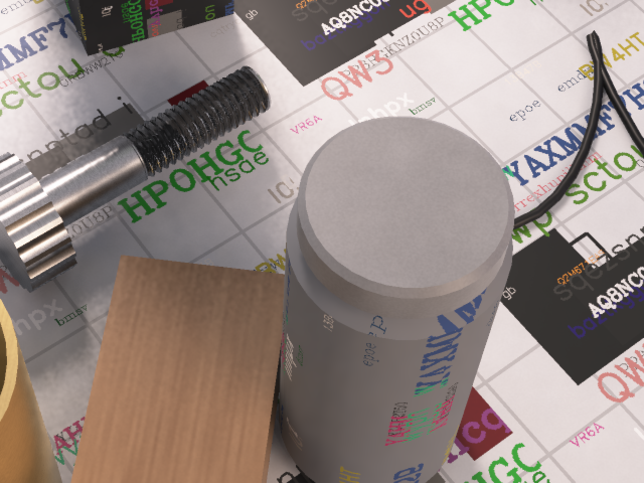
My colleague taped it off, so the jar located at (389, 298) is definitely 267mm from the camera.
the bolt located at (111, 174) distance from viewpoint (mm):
382
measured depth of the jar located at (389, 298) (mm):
267
